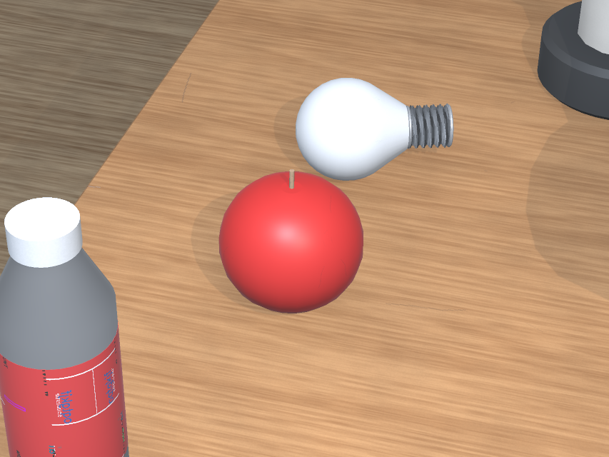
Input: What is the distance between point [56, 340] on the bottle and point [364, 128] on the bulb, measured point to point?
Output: around 28.4 centimeters
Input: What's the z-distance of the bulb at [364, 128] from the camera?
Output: around 82.4 centimeters
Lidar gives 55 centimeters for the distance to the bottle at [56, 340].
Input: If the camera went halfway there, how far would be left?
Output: 27.5 centimeters
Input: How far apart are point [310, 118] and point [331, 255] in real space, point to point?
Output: around 12 centimeters
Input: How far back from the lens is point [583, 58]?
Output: around 84.3 centimeters
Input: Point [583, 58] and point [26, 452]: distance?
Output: around 41.6 centimeters
